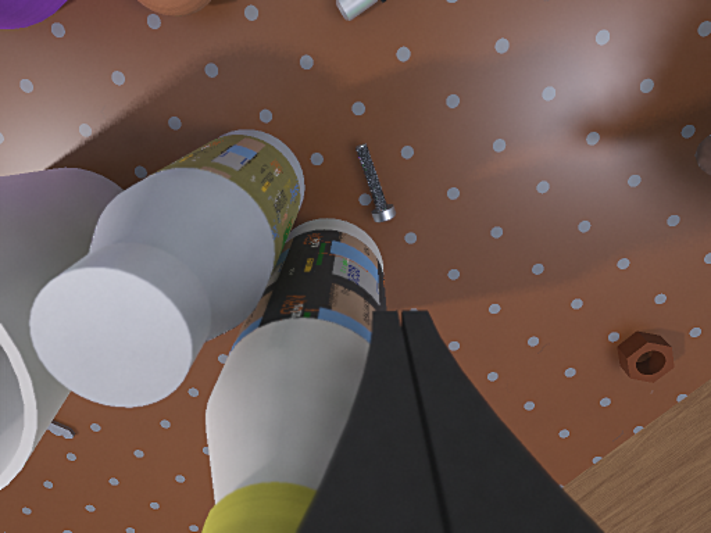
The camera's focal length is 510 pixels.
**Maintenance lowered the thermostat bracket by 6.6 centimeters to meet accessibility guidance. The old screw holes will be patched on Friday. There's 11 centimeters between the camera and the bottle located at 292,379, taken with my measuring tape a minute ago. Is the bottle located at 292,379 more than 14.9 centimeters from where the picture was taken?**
Nope

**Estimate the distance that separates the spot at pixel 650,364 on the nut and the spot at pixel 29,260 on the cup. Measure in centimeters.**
23.8 centimeters

